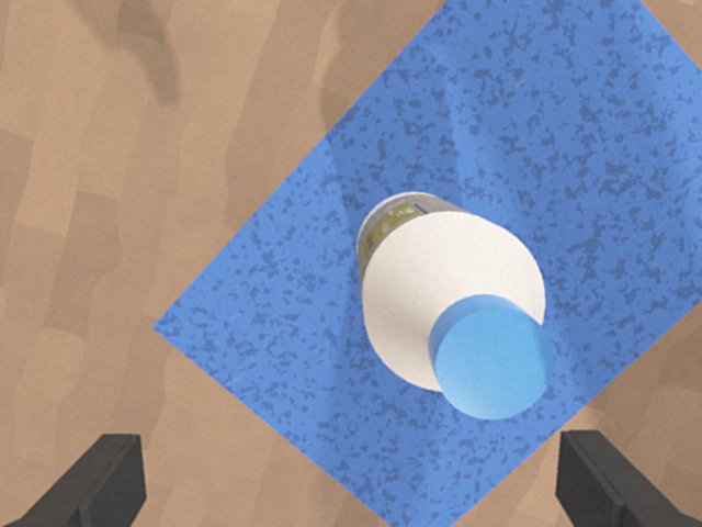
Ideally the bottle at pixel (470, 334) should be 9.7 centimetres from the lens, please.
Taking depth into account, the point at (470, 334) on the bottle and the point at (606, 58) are 21.6 centimetres apart.
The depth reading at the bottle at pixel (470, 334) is 13 centimetres.
